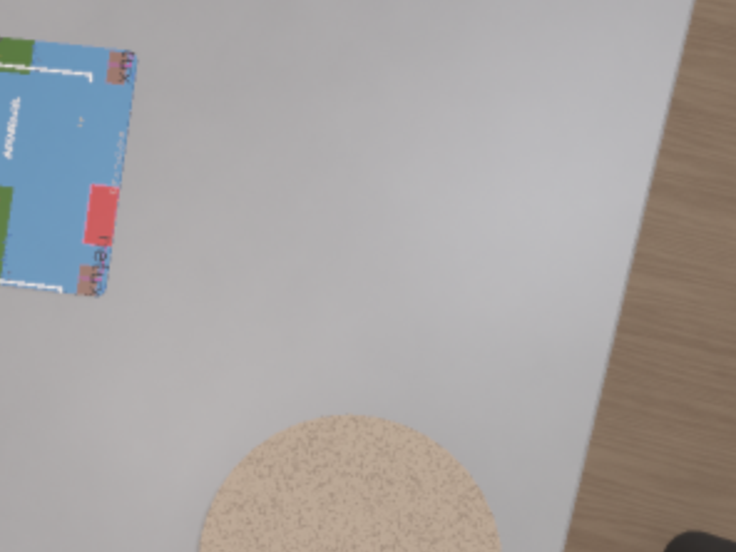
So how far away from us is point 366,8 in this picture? 228 mm.
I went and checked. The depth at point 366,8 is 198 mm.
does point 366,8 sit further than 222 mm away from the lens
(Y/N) N.
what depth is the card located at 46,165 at 178 mm.
